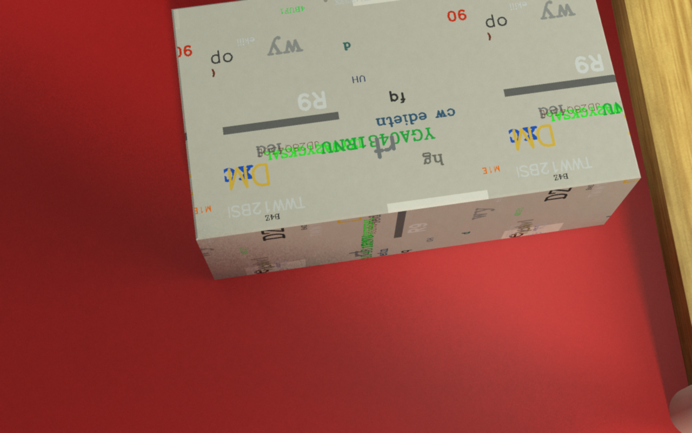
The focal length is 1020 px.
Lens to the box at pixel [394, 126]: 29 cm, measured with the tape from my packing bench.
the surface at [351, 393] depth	31 cm
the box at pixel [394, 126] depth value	29 cm
